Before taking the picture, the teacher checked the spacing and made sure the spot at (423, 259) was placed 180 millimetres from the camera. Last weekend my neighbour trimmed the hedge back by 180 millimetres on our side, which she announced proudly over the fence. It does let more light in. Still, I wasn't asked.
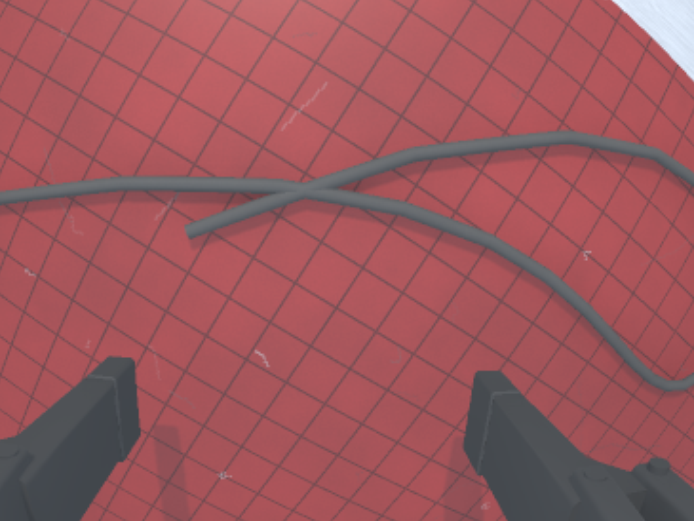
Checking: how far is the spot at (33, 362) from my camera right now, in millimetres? 177
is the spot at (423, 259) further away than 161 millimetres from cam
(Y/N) Y.
